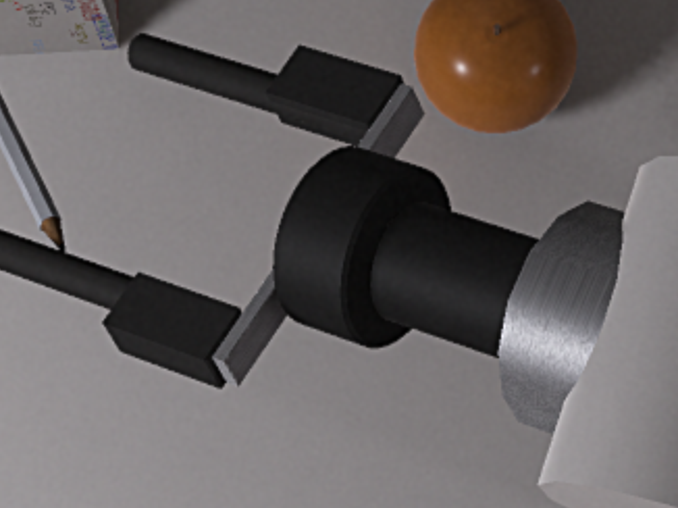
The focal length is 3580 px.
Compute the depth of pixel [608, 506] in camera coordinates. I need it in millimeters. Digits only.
1179
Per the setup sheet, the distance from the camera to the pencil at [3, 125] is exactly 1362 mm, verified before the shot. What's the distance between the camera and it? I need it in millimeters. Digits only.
1362
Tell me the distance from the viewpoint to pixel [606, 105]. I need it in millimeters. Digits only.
1578
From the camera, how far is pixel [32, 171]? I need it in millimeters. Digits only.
1343
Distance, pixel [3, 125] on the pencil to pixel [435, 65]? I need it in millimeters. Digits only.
239
